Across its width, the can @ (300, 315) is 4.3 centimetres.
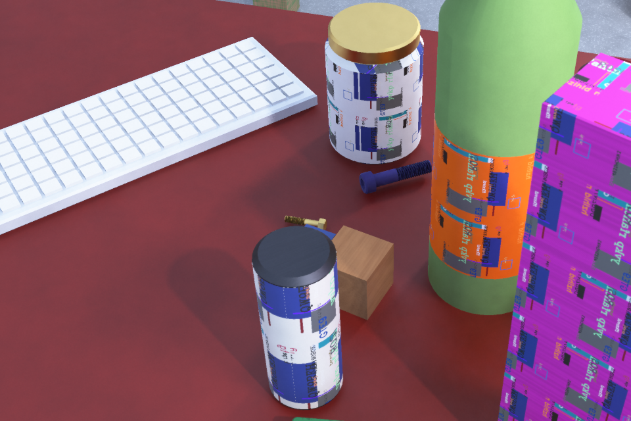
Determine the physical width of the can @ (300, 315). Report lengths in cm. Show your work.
Physical size ≈ 4.3 cm (from the question)
Answer: 4.3 cm
